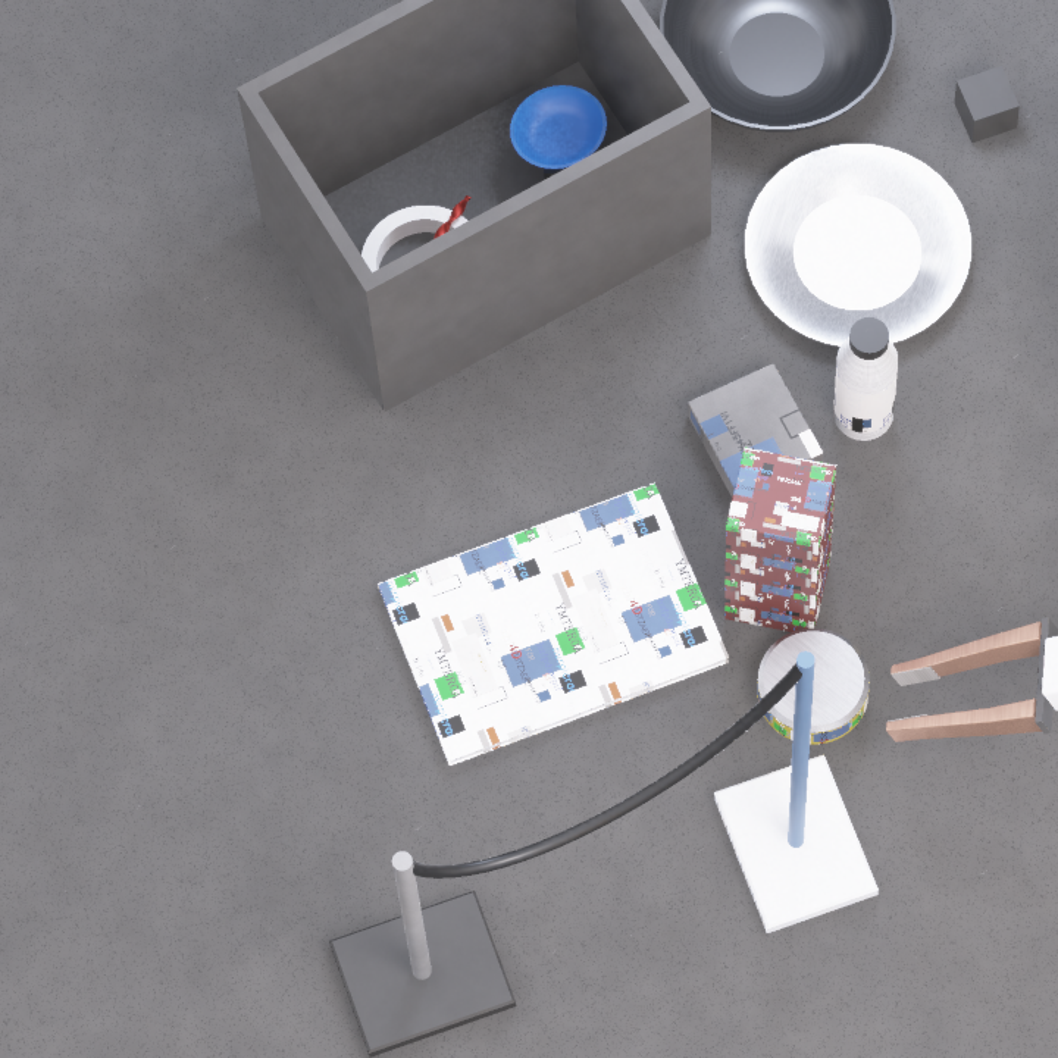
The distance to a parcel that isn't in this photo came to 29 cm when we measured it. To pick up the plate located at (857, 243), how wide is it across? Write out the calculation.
Depth ≈ 380.1 cm
Edge pixels: (745, 244), (970, 244)
Size in pixels = 970 − 745 = 225 px
Focal length ≈ 4790 px
True size = depth × size in pixels ÷ focal length = 380.1 × 225 ÷ 4790 = 17.9 cm
